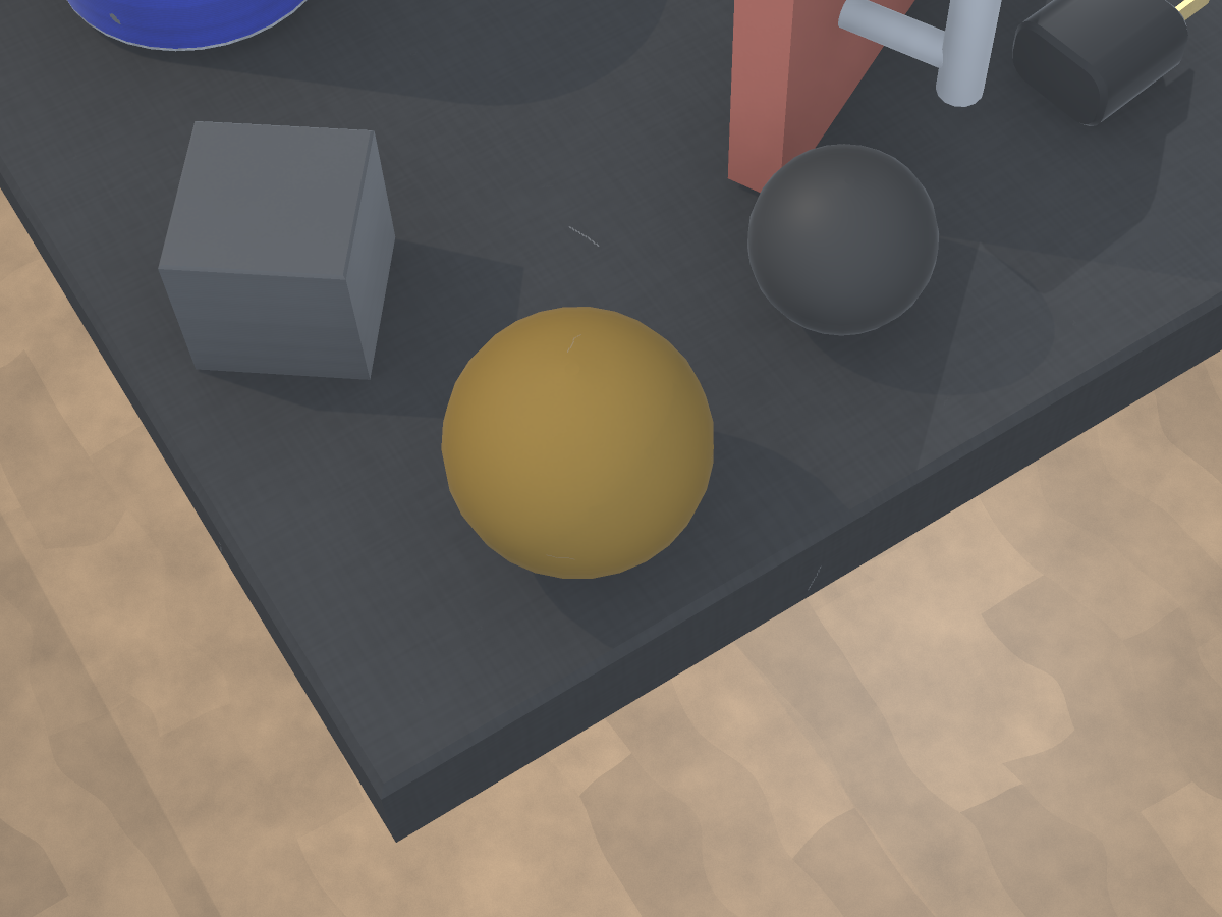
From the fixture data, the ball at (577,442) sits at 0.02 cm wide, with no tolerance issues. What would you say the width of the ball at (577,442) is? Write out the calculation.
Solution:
0.02 cm can't be right, so I'll go by the picture.
Depth ~ 40.9 cm
Edges: (442, 442), (713, 442)
Size in pixels = 713 - 442 = 271 px
Focal length ~ 2010 px
True size = depth * size in pixels / focal length = 40.9 * 271 / 2010 = 5.5 cm
